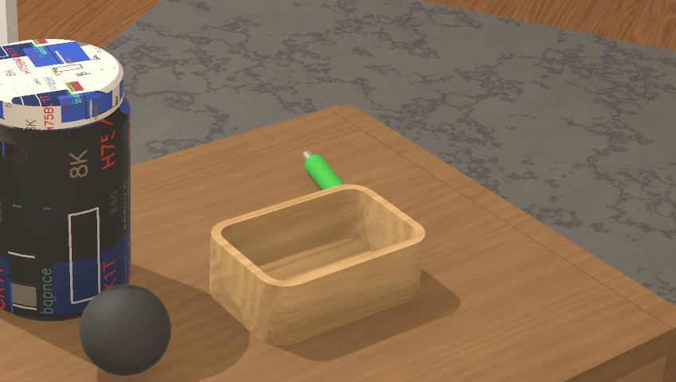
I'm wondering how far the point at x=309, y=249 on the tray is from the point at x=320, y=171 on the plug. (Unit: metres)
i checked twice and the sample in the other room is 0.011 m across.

0.069 m

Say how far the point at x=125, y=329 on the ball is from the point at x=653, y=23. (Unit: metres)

2.916 m

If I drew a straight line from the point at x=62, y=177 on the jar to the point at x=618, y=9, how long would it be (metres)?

2.949 m

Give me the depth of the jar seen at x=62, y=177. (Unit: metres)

0.624 m

